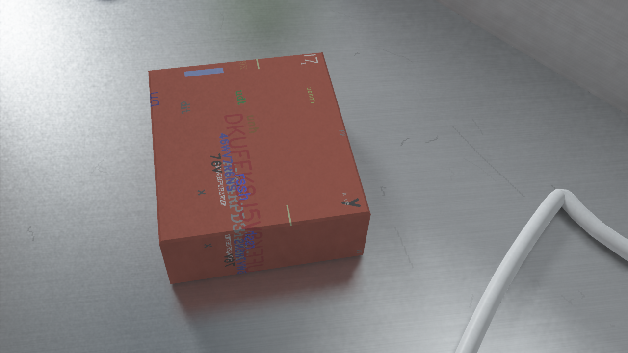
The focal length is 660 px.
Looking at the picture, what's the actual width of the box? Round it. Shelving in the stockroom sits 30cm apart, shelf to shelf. Approximately 7cm
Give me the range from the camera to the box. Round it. Approximately 23cm
